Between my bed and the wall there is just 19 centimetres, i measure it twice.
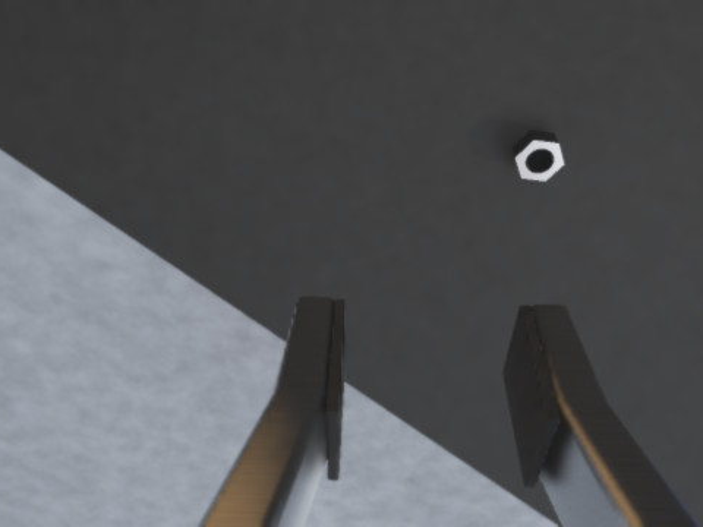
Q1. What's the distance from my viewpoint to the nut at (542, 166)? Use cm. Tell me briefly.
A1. It's roughly 19 cm from the lens.

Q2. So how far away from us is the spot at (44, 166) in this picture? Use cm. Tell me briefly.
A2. 20.3 cm from the camera.

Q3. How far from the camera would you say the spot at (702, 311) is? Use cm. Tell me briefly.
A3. 22.8 cm.

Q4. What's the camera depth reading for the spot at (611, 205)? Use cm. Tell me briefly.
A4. It's about 20.2 cm away.

